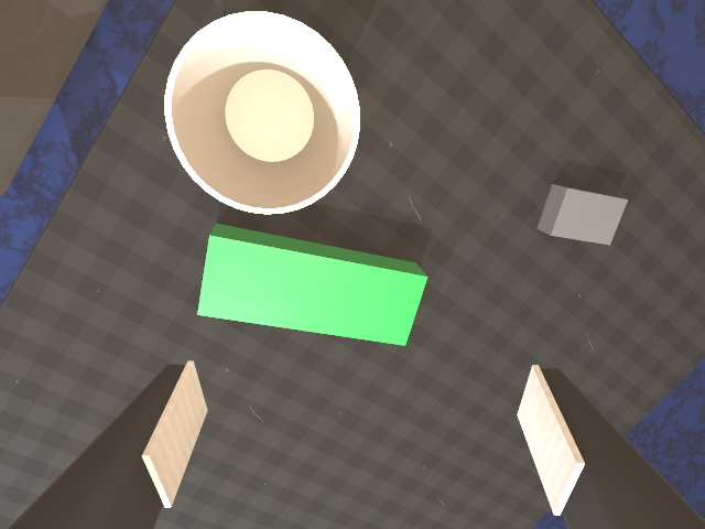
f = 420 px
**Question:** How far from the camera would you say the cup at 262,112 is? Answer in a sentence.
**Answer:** The camera sees the cup at 262,112 at a depth of 0.279 m.

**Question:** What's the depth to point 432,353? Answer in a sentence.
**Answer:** The camera sees point 432,353 at a depth of 0.371 m.

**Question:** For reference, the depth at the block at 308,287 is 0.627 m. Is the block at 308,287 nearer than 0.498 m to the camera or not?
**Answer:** no

